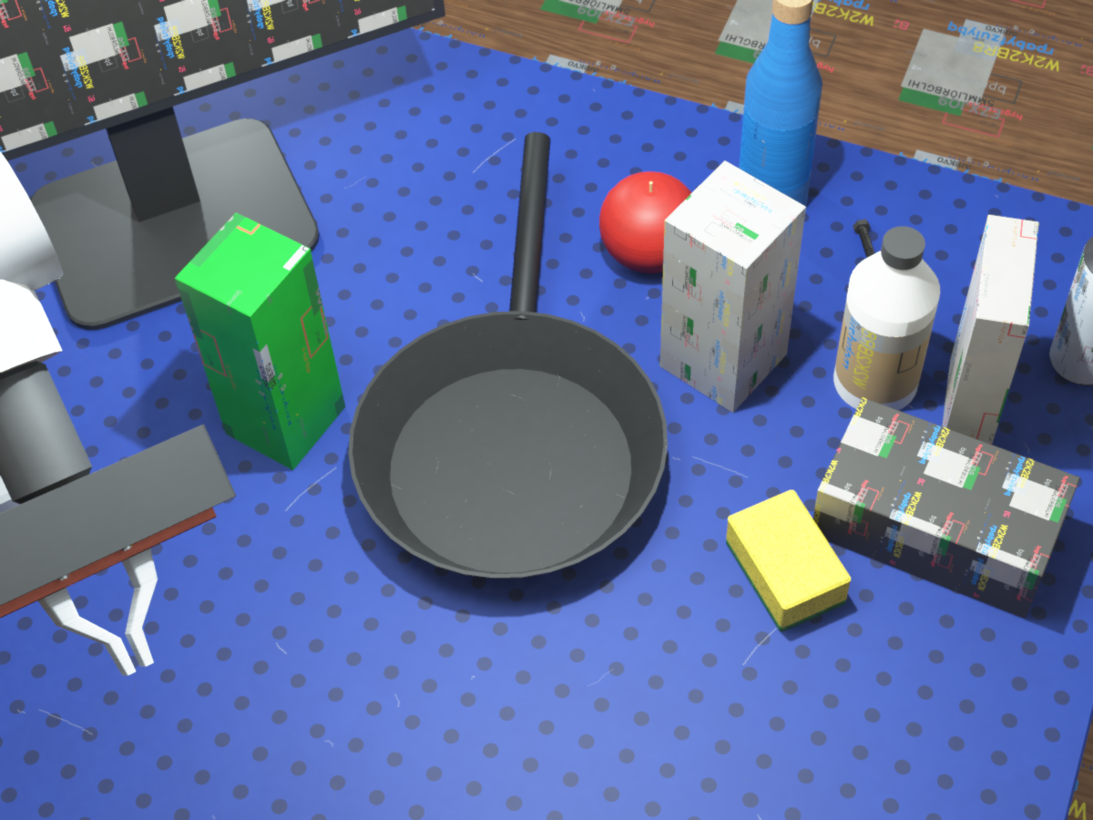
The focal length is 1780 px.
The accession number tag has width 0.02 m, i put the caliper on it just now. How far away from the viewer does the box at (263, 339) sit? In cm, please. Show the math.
True size ≈ 9.5 cm
Opposite edges: (202, 361), (325, 321)
Size in pixels = sqrt((325 - 202)^2 + (361 - 321)^2) = 129 px
Depth = focal length * true size / size in pixels = 1780 * 9.5 / 129 = 131.1 cm
